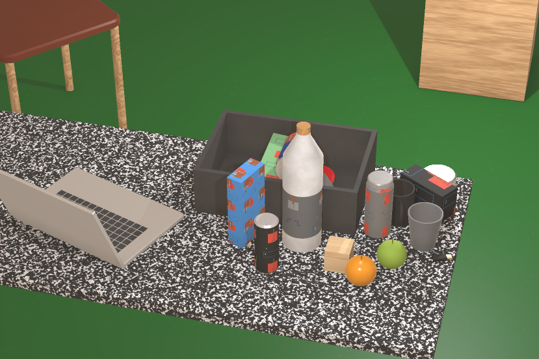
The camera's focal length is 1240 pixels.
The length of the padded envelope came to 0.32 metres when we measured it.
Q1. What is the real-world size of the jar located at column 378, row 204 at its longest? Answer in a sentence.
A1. My estimate is 0.16 metres.

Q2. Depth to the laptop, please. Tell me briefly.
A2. Around 2.66 metres.

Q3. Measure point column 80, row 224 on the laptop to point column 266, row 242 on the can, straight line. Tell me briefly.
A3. Roughly 0.4 metres in a straight line.

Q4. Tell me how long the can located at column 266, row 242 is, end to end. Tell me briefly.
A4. Approximately 0.14 metres.

